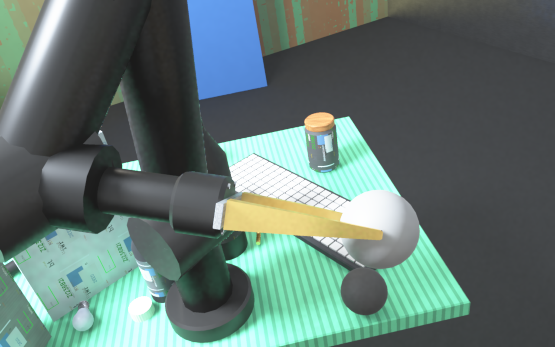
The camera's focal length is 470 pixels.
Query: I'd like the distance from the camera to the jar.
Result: 941 millimeters
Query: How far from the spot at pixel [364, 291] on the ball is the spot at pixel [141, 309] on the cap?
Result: 345 millimeters
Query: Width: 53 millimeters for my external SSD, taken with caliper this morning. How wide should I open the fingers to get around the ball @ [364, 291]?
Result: 64 millimeters
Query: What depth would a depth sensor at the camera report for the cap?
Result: 724 millimeters
